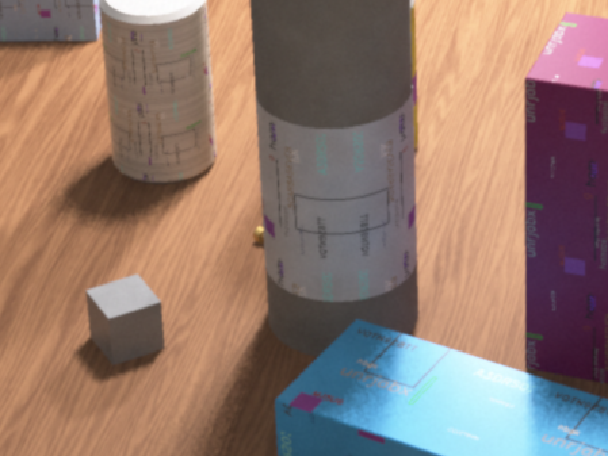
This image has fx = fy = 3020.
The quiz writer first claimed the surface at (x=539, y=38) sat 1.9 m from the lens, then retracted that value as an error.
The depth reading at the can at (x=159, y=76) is 1.85 m.
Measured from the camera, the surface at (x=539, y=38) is 2.03 m away.
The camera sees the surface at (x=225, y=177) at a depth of 1.9 m.
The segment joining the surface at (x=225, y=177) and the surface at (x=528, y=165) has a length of 0.31 m.
